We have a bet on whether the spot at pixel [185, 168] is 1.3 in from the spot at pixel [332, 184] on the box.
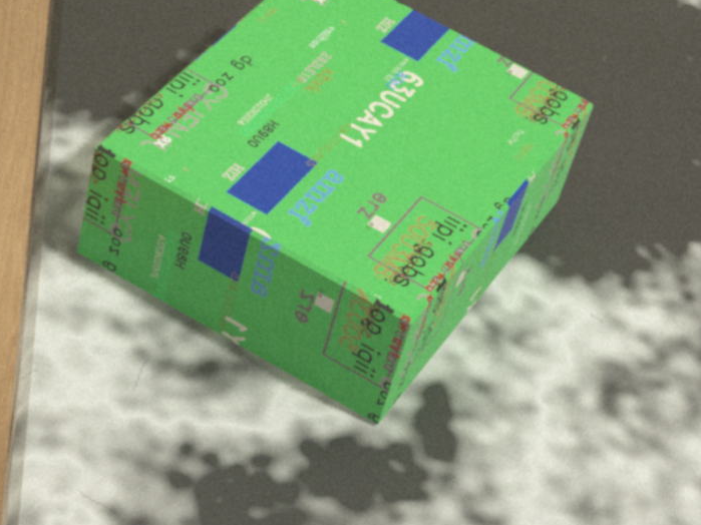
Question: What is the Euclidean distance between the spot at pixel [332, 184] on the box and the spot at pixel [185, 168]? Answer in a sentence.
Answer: They're about 1.1 in apart.

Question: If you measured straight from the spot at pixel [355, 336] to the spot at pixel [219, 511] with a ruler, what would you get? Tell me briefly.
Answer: Somewhere around 1.6 in.

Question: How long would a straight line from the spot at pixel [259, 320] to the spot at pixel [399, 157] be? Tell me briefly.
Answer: About 1.7 in apart.

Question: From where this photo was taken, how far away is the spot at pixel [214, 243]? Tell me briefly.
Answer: Close to 15.4 in.

